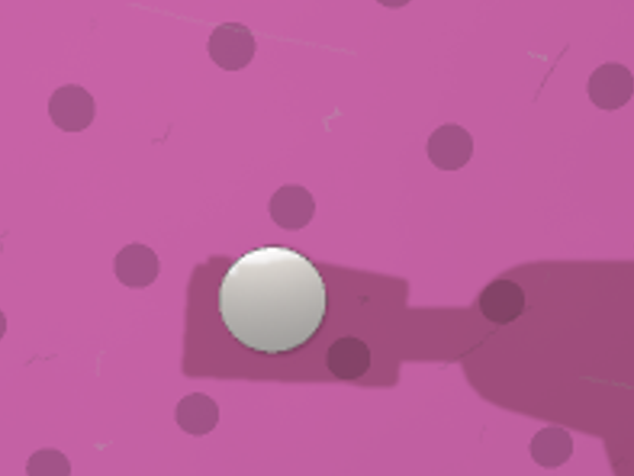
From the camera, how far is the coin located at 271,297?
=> That's 25.9 centimetres.
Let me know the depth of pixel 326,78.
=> Pixel 326,78 sits about 25.5 centimetres away.
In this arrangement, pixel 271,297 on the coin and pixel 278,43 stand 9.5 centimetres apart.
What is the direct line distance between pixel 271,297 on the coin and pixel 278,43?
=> It comes to 9.5 centimetres.
